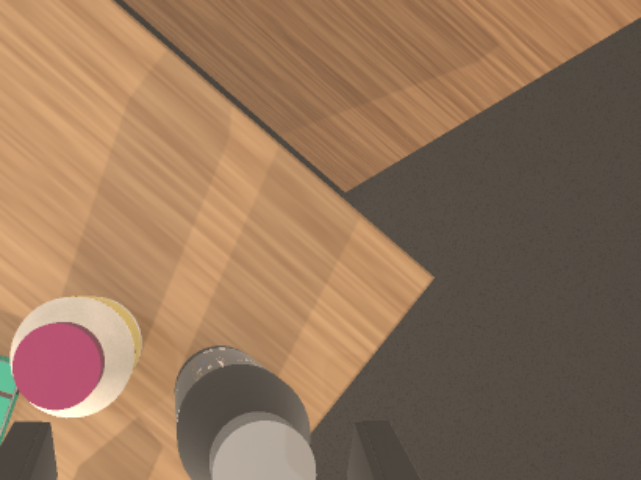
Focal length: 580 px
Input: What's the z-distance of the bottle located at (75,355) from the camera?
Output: 18.7 cm
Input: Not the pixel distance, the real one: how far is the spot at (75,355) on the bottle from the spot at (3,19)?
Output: 20.4 cm
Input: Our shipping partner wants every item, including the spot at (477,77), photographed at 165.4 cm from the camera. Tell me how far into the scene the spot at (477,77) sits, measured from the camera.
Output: 57.3 cm
